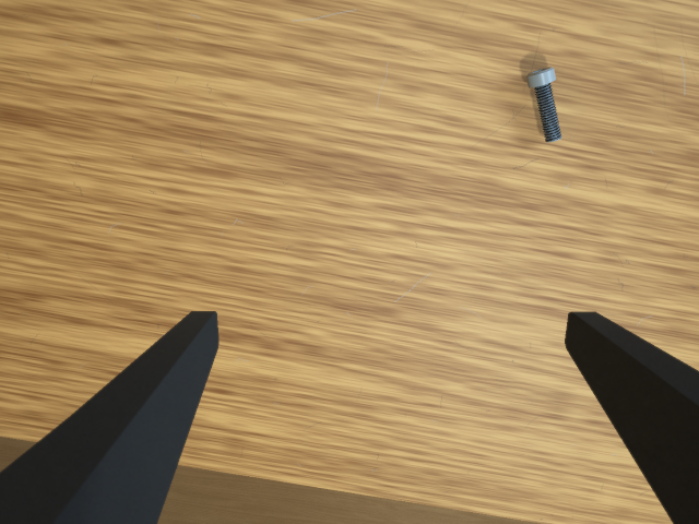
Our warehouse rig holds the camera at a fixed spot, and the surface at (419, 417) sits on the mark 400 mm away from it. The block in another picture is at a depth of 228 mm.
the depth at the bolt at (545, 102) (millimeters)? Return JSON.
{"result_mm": 321}
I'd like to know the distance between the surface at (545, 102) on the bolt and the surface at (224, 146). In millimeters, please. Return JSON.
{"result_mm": 185}
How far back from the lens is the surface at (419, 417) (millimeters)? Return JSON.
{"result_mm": 400}
